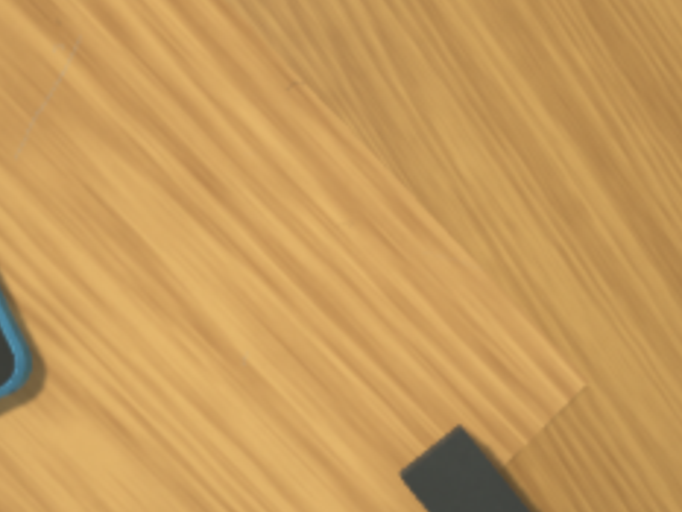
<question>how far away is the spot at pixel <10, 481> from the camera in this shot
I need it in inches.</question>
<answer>10.1 inches</answer>
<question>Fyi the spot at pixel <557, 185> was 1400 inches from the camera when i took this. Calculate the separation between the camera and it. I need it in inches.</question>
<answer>That 1400 inches doesn't fit this picture. I'd estimate 10.2 inches.</answer>
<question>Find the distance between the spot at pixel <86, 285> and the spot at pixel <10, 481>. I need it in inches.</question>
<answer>2.5 inches</answer>
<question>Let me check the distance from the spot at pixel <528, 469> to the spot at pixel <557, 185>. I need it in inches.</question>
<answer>3.5 inches</answer>
